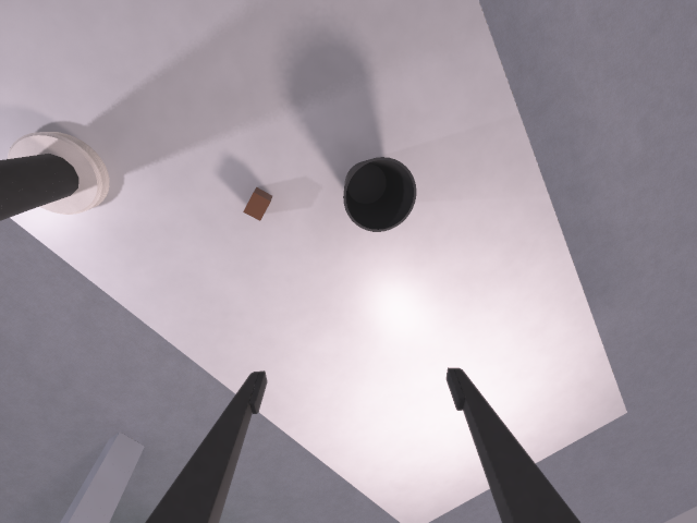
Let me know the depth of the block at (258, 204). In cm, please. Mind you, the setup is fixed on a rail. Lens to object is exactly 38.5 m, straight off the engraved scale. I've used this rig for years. 38.5 m can't be right. It looks like about 38.5 cm.
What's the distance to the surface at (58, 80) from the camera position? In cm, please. 33.4 cm.
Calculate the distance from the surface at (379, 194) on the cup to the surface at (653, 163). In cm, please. 167.5 cm.
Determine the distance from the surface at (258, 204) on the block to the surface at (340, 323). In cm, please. 23.3 cm.
